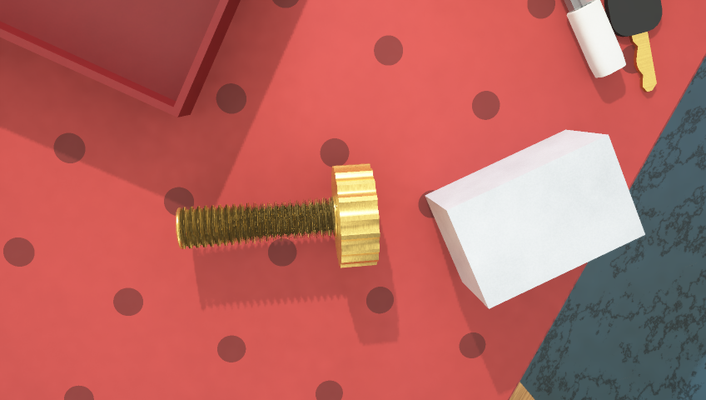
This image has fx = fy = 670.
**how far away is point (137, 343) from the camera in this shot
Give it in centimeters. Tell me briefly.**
33.5 centimetres.

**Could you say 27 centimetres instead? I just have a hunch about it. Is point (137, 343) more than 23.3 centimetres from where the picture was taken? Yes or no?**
Yes

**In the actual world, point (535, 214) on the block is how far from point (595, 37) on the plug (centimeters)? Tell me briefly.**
~9.5 centimetres

